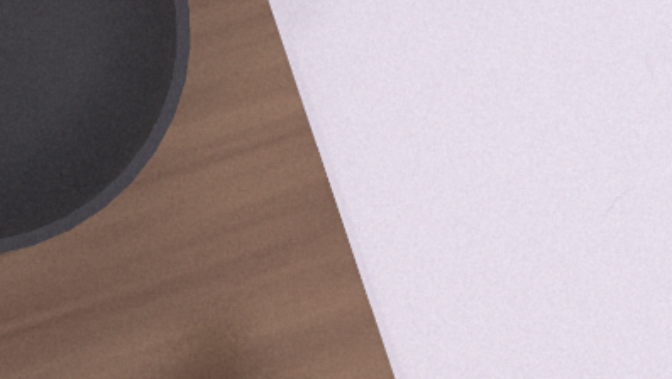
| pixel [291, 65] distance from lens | 0.21 metres |
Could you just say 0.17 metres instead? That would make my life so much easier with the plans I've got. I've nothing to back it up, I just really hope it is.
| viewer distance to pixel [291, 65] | 0.21 metres |
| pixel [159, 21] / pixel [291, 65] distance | 0.04 metres |
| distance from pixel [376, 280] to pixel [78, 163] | 0.08 metres |
